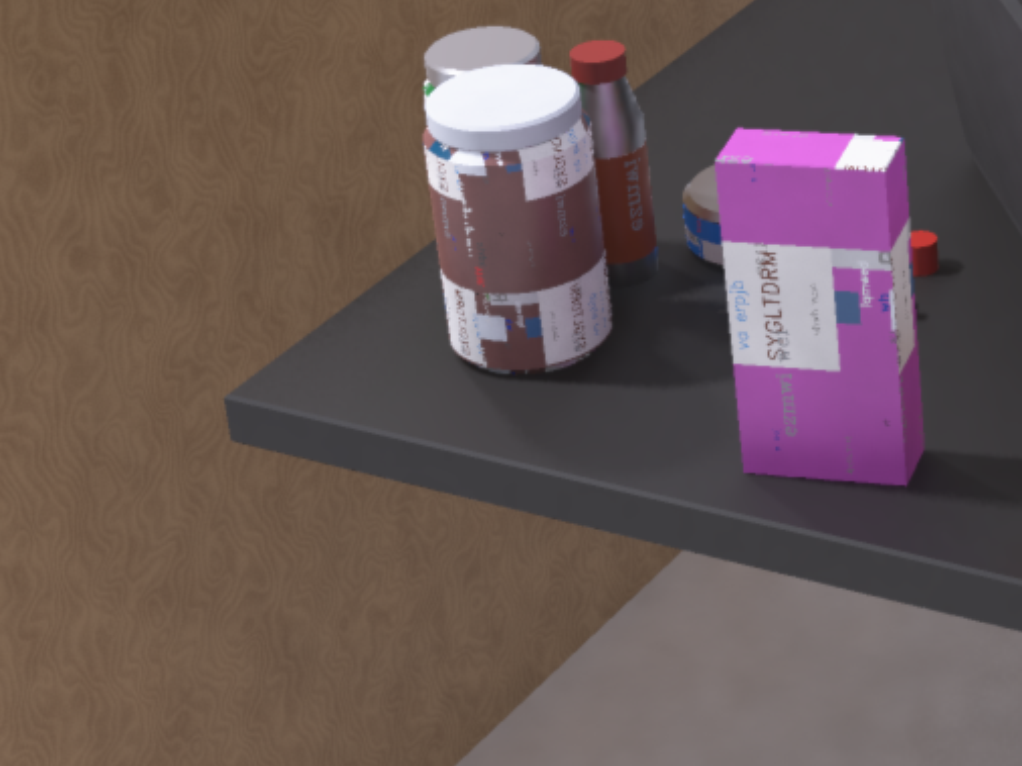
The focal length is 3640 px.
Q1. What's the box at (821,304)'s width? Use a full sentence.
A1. Measured across, the box at (821,304) comes to 0.3 feet.

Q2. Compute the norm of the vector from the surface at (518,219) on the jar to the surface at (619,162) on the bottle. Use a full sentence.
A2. The straight-line distance between the surface at (518,219) on the jar and the surface at (619,162) on the bottle is 0.4 feet.

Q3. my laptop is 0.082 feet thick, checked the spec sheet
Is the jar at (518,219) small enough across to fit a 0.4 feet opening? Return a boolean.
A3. true

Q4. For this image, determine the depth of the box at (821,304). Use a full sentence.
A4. The box at (821,304) is at a depth of 5.8 feet.

